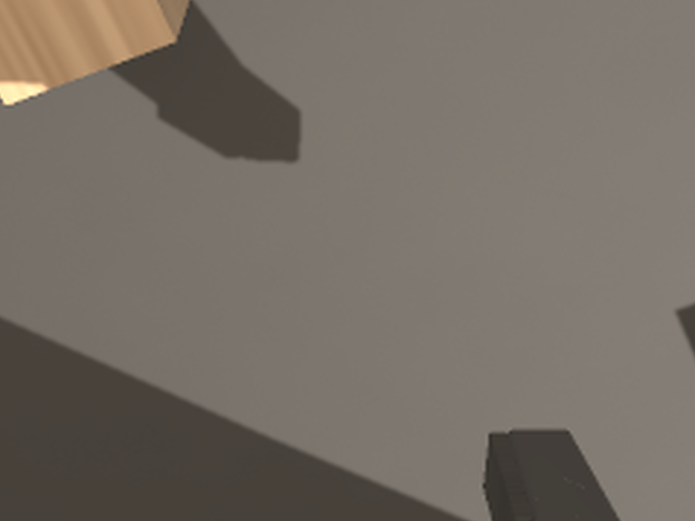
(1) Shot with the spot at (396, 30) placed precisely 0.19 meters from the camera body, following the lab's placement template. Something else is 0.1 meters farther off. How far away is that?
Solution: 0.29 meters
